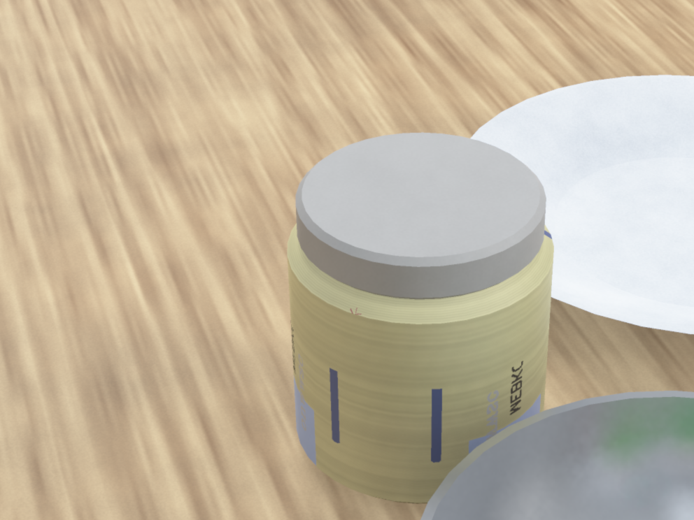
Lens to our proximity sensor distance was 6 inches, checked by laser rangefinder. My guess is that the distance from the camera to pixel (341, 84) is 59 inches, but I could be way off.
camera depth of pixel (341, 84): 29.1 inches
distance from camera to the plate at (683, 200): 25.1 inches
